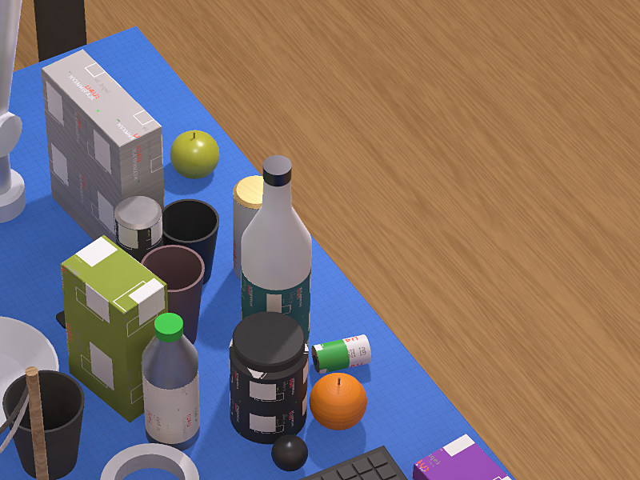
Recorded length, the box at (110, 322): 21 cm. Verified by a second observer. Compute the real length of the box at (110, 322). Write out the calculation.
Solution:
Physical size = 21.0 cm (from the question)
Answer: 21.0 cm
